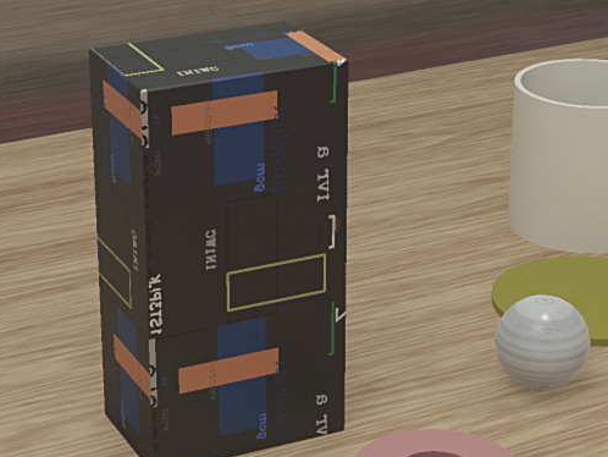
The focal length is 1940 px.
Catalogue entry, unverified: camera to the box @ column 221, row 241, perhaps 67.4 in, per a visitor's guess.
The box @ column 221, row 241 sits 30.9 in from the camera.
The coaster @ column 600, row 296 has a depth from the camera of 38 in.
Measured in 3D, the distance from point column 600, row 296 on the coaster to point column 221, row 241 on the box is 10.1 in.
